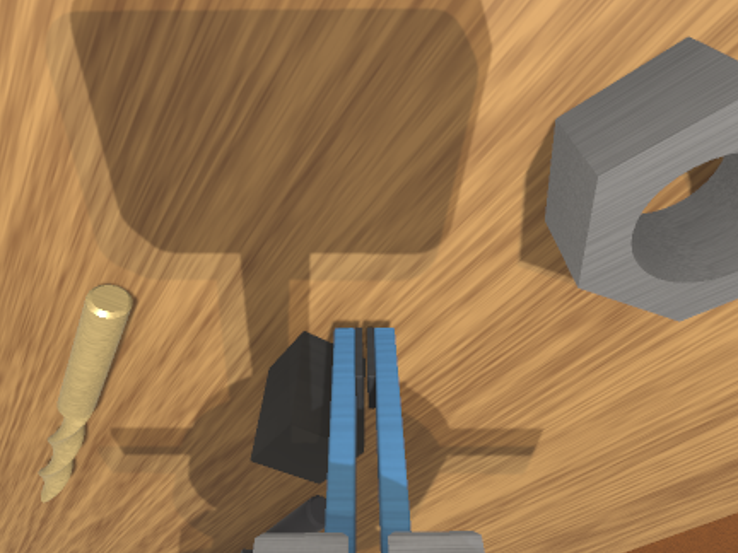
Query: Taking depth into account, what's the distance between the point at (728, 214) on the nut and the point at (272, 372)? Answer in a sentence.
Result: A straight line from the point at (728, 214) on the nut to the point at (272, 372) would be 10.6 centimetres long.
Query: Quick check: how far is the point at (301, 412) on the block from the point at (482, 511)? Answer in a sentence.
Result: A string stretched from the point at (301, 412) on the block to the point at (482, 511) would measure 11.9 centimetres.
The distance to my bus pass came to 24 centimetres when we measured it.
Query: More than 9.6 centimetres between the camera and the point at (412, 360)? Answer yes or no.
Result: Yes
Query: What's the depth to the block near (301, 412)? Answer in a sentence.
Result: Measured from the camera, the block near (301, 412) is 10.6 centimetres away.
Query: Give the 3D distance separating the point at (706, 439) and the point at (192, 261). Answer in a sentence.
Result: The direct distance between the point at (706, 439) and the point at (192, 261) works out to 16.2 centimetres.
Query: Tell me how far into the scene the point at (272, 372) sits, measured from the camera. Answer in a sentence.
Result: The camera is separated from the point at (272, 372) by 12.8 centimetres.
